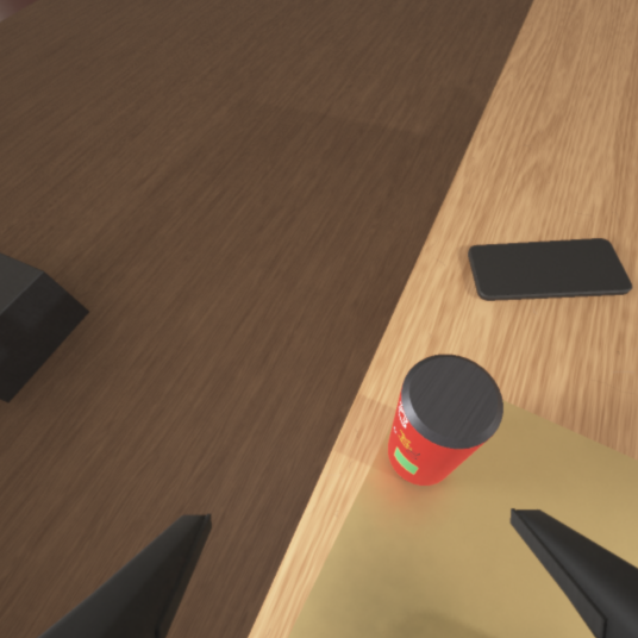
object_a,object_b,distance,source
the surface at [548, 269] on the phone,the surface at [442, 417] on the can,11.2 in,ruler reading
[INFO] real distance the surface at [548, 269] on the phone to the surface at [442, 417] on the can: 11.2 in
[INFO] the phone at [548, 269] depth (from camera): 15.8 in
